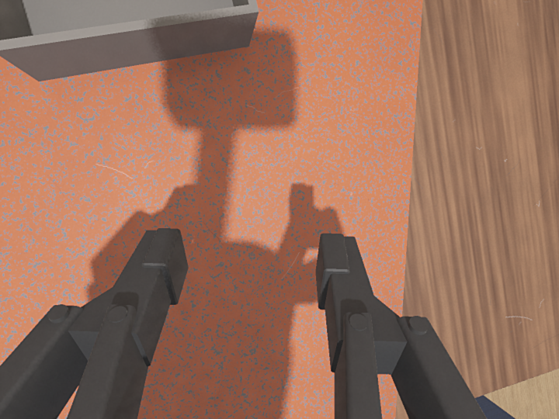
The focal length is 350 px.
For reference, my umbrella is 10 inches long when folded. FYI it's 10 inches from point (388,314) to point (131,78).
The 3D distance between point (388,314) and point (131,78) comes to 10 inches.
